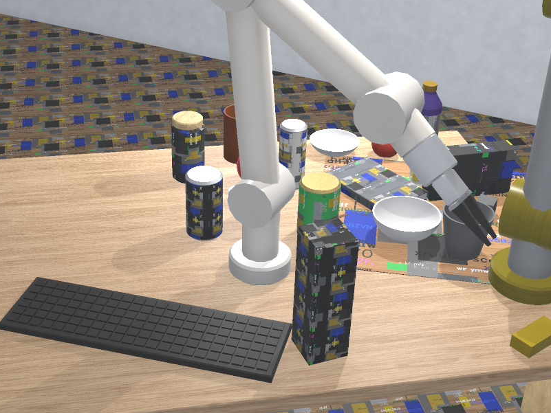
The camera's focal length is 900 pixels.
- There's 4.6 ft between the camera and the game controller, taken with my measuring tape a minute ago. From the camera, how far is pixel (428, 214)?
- 5 ft.
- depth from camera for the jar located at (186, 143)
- 6 ft.
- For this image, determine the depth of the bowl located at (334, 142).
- 6 ft.
